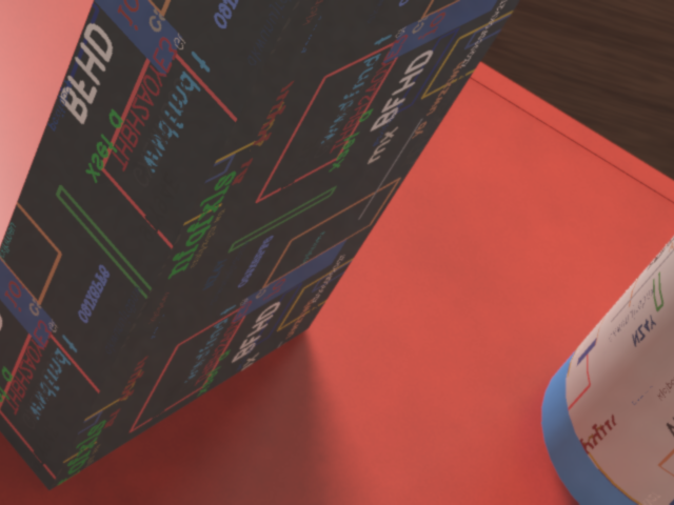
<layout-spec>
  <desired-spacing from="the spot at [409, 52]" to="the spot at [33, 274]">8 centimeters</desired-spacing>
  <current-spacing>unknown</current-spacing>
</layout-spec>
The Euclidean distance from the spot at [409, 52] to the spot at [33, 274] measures 9.7 centimeters.
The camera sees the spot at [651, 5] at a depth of 110.1 centimeters.
